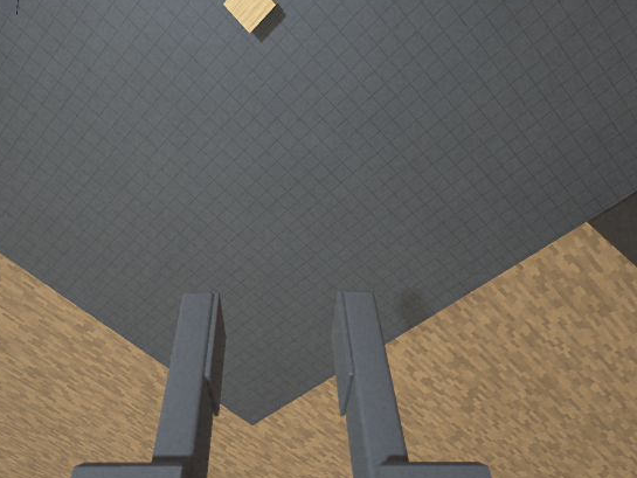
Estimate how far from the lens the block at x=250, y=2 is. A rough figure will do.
12 inches
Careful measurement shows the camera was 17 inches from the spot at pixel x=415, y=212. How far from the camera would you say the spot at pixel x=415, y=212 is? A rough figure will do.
17 inches
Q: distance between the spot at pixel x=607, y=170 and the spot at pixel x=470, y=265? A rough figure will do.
6 inches
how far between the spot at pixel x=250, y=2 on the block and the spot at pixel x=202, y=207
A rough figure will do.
7 inches
